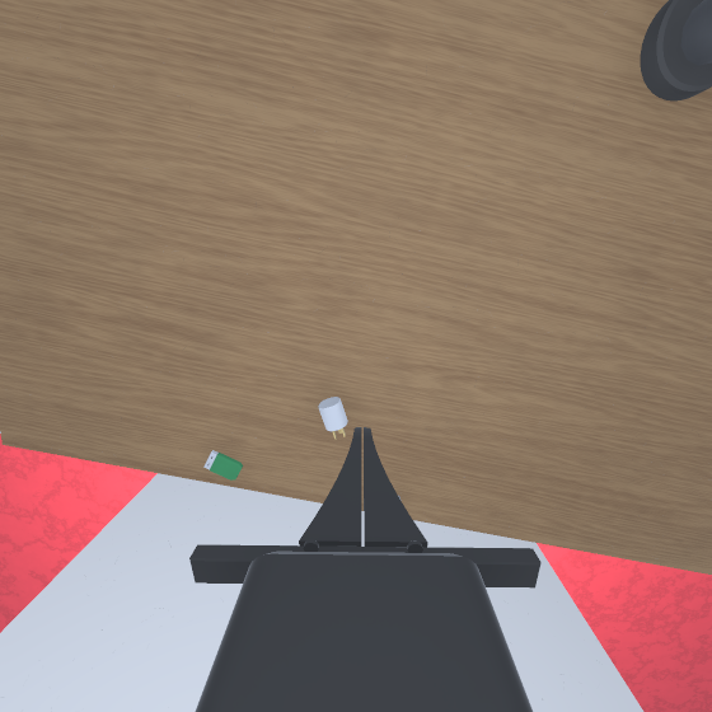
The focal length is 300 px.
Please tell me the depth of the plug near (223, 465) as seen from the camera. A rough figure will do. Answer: roughly 43 cm
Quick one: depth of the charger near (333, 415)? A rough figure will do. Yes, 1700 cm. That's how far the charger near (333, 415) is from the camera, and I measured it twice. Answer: It looks closer to 38 cm, so I'd double-check that 1700 cm.
